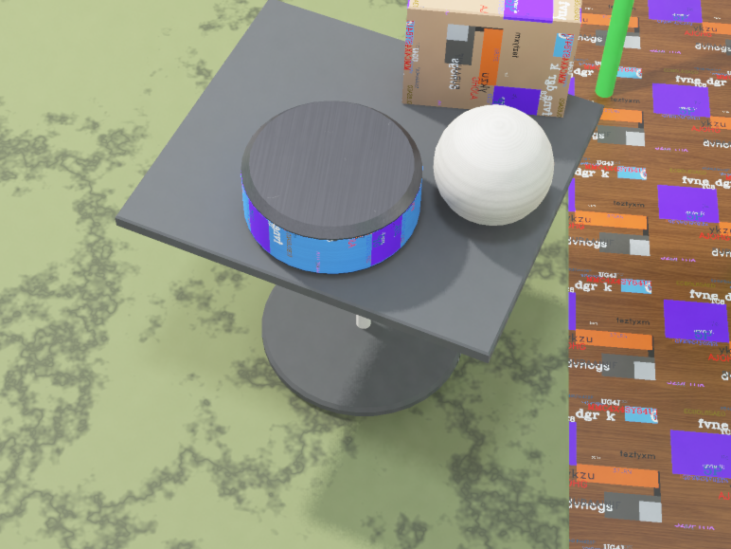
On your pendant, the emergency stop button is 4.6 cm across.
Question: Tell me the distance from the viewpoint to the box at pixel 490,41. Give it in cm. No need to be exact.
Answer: 68 cm

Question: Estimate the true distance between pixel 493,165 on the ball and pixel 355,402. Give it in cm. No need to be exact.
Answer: 20 cm

